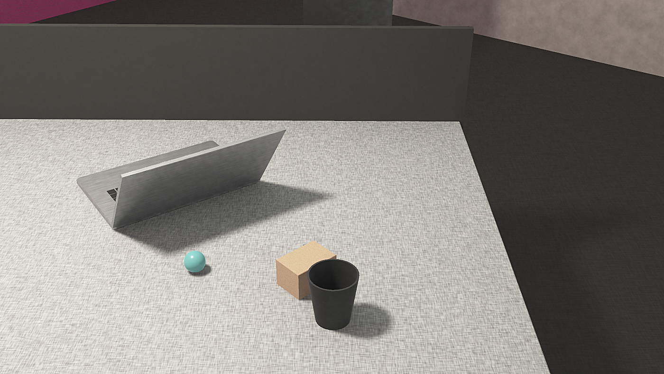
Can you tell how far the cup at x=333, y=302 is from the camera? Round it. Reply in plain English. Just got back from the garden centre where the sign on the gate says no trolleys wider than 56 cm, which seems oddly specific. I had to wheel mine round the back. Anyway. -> The scene depth at the cup at x=333, y=302 is 113 cm.
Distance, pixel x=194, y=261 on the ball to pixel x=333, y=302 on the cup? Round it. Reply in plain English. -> In the real scene, pixel x=194, y=261 on the ball and pixel x=333, y=302 on the cup are separated by 30 cm, point to point.
